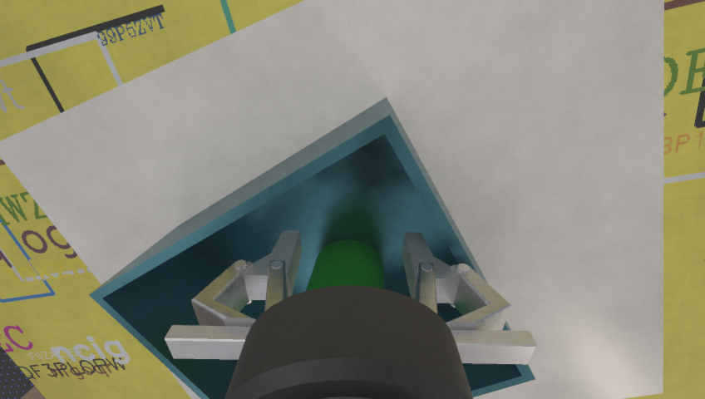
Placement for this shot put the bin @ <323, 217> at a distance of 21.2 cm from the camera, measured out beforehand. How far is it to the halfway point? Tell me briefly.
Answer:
Going by the figure you gave, it's 10.6 cm.
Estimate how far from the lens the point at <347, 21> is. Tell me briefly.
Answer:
16.7 cm.
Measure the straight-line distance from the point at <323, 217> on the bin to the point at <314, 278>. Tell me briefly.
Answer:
Straight line: 4.3 cm.
